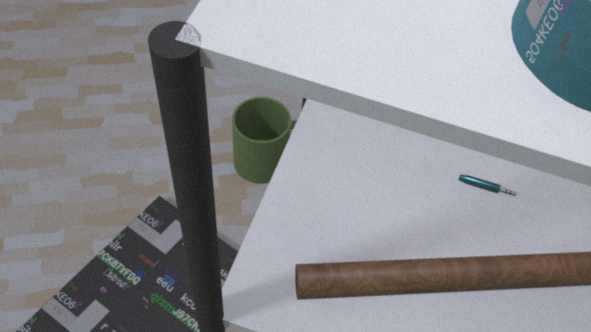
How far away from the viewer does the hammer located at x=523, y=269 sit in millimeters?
447 millimetres
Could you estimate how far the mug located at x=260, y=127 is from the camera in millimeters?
840 millimetres
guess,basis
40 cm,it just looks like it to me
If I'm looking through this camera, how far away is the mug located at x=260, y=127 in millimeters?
840 millimetres
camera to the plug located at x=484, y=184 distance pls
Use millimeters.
509 millimetres
